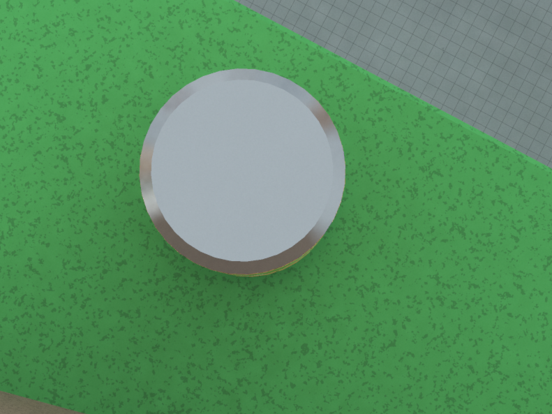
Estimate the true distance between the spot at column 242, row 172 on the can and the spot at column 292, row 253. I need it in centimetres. 3 cm
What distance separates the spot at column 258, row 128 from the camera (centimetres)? 63.6 cm
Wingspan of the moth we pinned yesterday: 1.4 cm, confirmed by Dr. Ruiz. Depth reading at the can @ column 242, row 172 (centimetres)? 63.5 cm
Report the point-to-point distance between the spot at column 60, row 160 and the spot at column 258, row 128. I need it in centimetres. 14.4 cm
